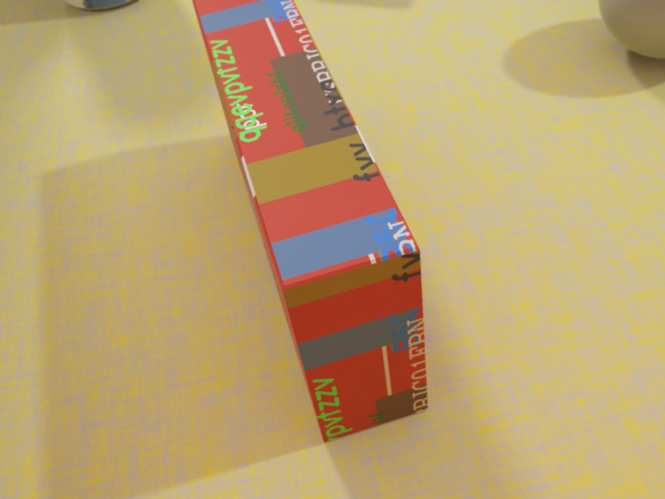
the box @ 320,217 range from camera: 20 centimeters
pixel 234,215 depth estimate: 33 centimeters
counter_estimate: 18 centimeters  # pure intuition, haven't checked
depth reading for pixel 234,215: 33 centimeters
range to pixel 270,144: 23 centimeters
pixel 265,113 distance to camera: 24 centimeters
